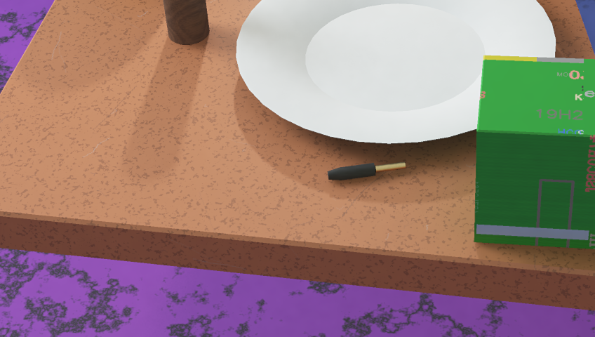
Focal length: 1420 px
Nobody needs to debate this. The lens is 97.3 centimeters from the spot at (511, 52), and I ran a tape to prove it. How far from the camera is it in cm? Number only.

97.3

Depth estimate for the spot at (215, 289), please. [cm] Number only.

203.2

